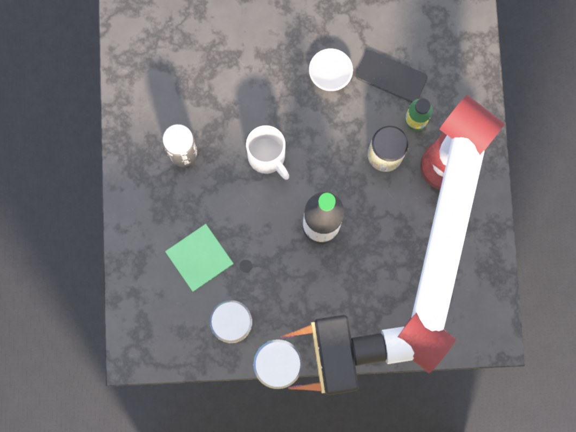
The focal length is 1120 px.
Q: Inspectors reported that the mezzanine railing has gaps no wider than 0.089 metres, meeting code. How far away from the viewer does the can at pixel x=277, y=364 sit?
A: 1.94 metres.
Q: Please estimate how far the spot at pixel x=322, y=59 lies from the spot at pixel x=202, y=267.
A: The distance is about 0.51 metres.
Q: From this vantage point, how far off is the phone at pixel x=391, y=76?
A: I'd say 2.38 metres.
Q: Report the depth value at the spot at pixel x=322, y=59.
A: 2.38 metres.
